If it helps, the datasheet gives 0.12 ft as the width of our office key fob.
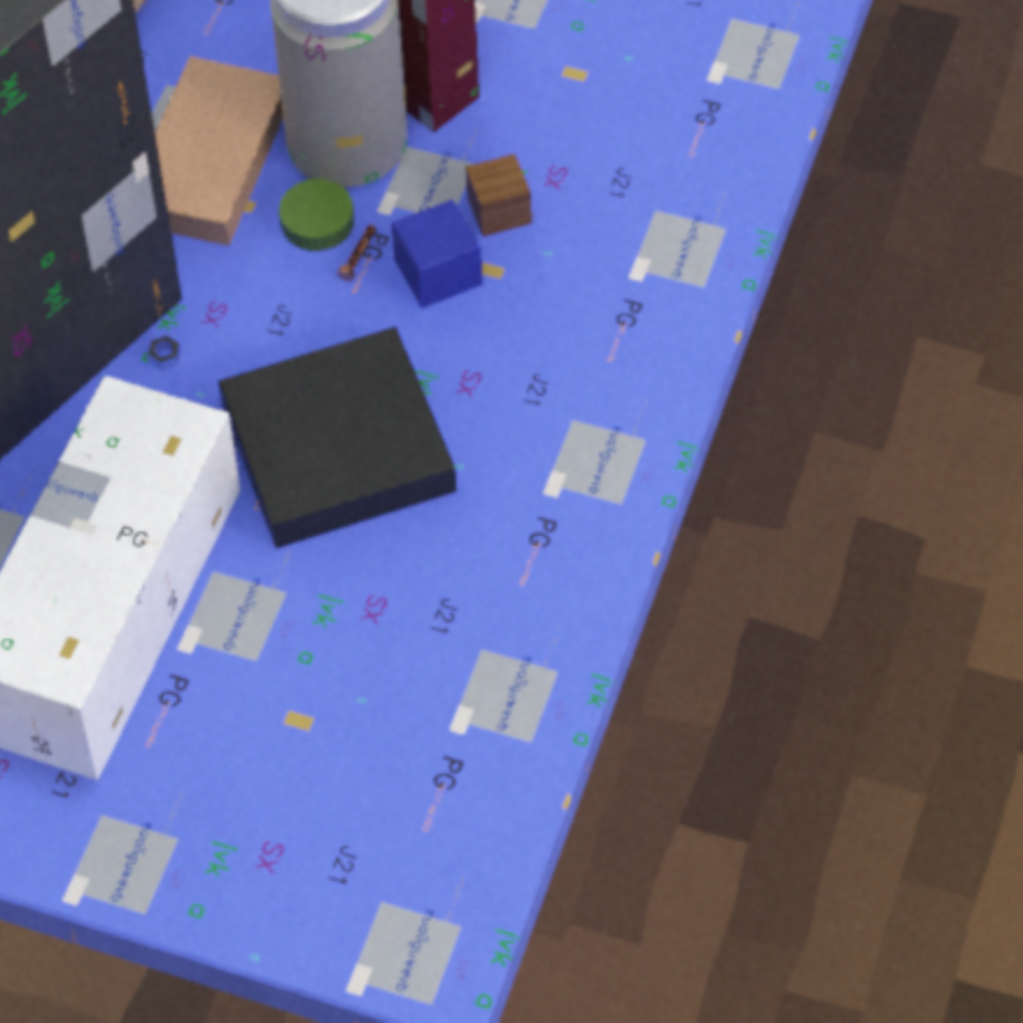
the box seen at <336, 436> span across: 0.3 ft
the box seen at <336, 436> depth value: 6.1 ft
